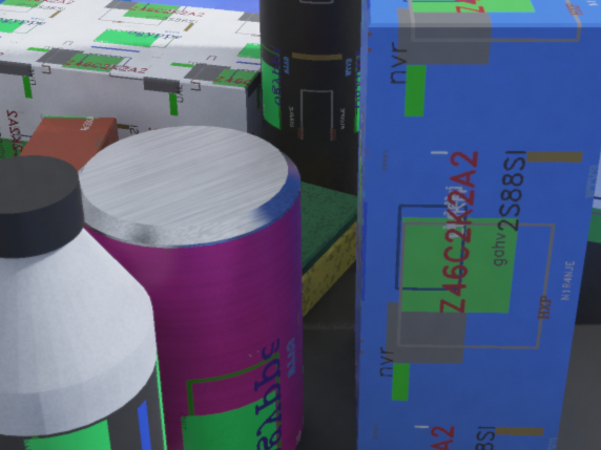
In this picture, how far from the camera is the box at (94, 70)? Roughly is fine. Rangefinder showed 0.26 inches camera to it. It looks closer to 21 inches, so I'd double-check that 0.26 inches.
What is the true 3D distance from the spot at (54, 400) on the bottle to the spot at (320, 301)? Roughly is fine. 8 inches
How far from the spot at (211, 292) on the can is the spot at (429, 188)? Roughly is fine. 3 inches
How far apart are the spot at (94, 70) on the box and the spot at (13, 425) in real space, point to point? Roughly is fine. 11 inches
